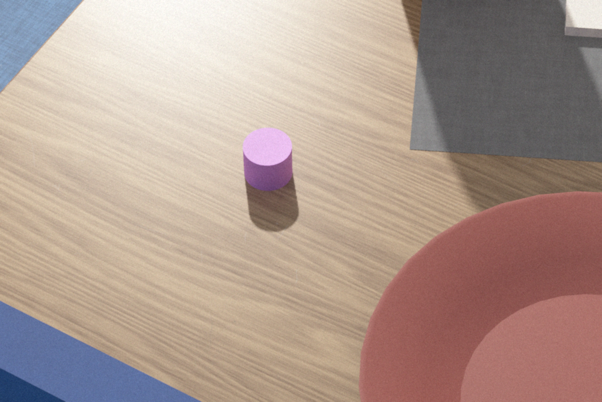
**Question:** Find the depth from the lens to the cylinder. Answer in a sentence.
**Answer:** The distance from the camera to the cylinder is 103.3 centimeters.

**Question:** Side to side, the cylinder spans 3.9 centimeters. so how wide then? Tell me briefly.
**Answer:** In reality, the cylinder is 3.9 centimeters wide.

